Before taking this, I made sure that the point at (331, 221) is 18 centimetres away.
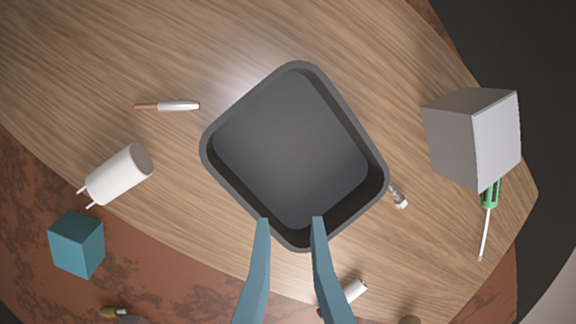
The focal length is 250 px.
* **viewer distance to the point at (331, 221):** 18 centimetres
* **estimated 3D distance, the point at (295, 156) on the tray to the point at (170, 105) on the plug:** 9 centimetres
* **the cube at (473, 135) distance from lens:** 13 centimetres
